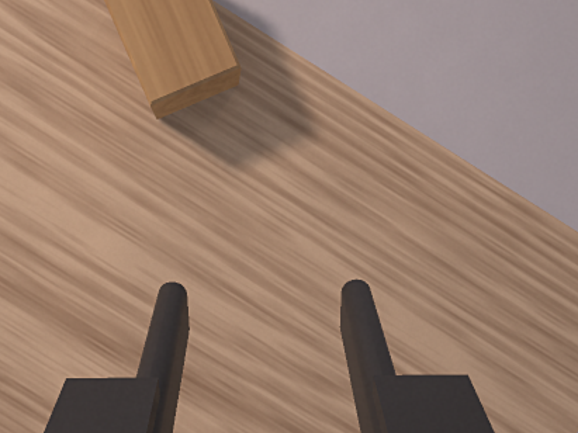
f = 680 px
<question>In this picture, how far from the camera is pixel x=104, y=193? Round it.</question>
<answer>Pixel x=104, y=193 is at a depth of 27 centimetres.</answer>
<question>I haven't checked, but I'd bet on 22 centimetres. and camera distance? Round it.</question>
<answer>Seen from the camera, pixel x=104, y=193 lies at a depth of 27 centimetres.</answer>
